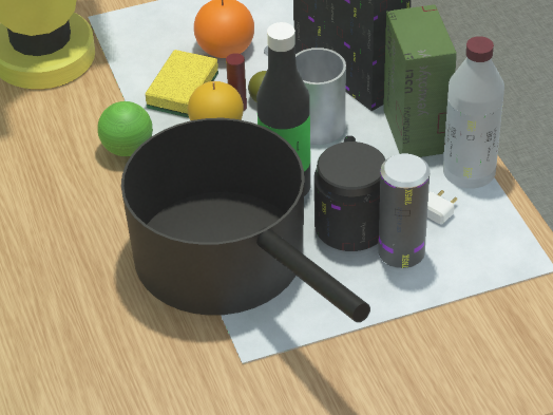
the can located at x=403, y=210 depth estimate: 1.64 m.
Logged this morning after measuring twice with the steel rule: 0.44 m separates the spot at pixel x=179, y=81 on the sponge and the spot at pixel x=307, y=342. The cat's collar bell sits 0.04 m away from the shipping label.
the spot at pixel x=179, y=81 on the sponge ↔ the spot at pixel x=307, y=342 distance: 0.44 m.
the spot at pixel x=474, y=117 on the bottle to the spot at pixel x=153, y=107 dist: 0.42 m.
